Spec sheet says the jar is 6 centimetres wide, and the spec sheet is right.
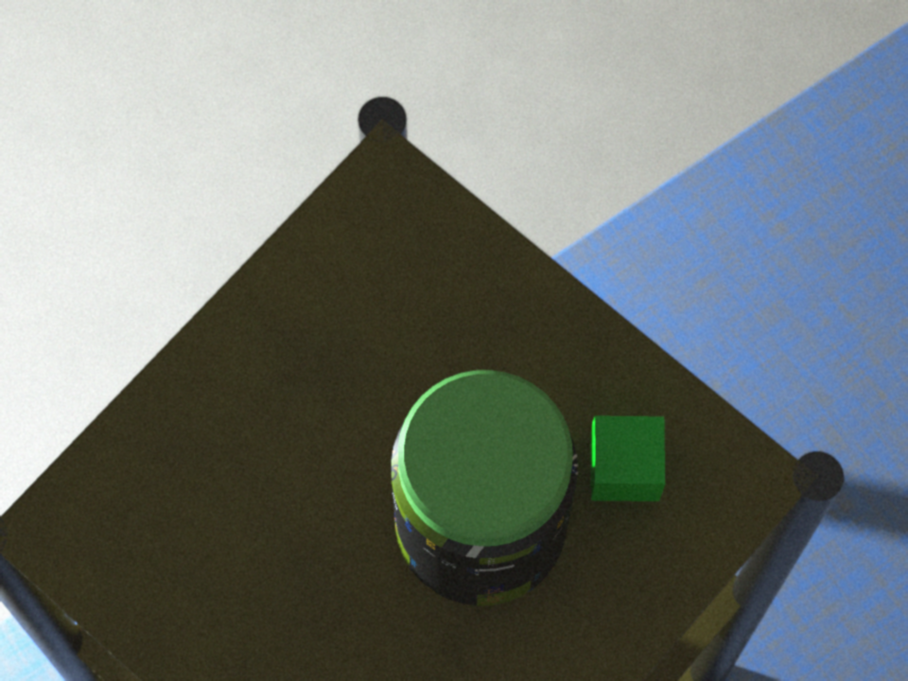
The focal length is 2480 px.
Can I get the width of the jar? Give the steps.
Physical size = 6.0 cm (from the question)
There's nothing to calculate: the width is 6.0 cm.
